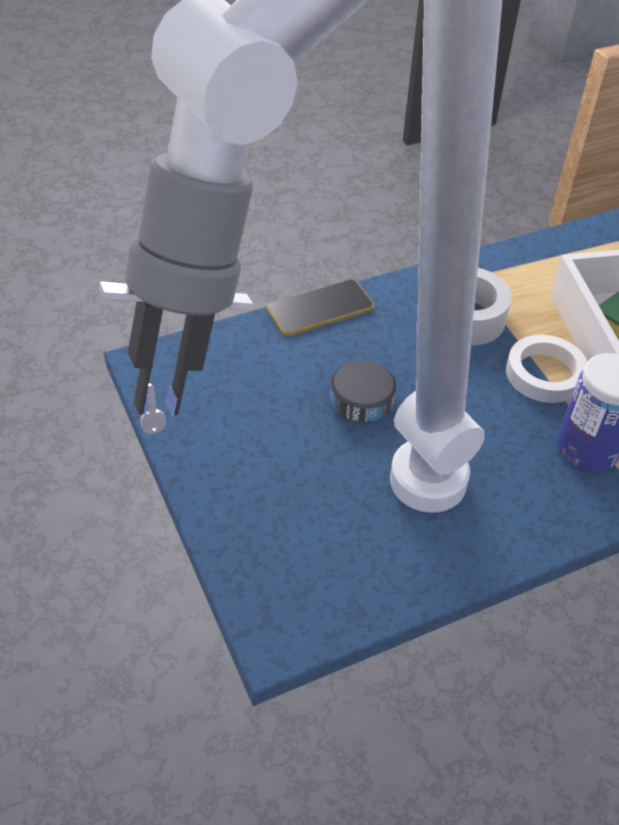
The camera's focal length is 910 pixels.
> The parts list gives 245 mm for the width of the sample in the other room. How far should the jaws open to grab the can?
83 mm
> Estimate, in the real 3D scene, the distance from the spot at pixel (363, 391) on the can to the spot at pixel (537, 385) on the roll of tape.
234 mm
